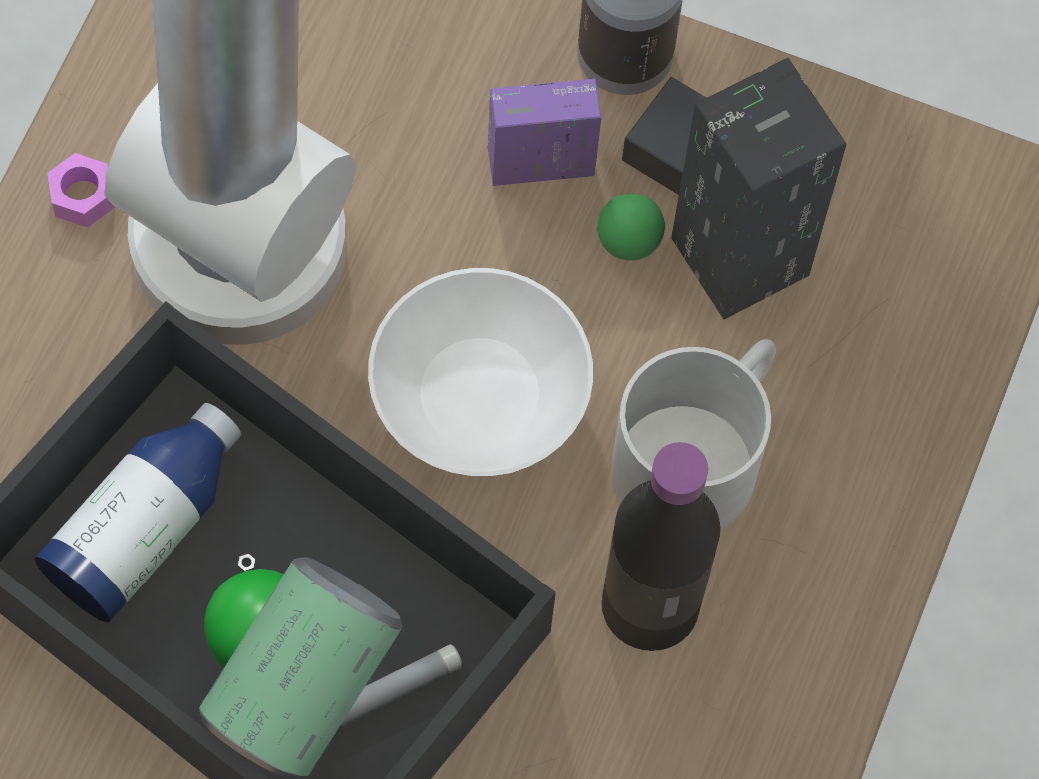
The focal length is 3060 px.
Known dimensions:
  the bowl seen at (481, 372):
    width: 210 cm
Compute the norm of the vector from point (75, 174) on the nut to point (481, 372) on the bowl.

29 cm

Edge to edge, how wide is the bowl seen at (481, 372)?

Roughly 14 cm. The 210 cm figure must have the wrong number or unit.

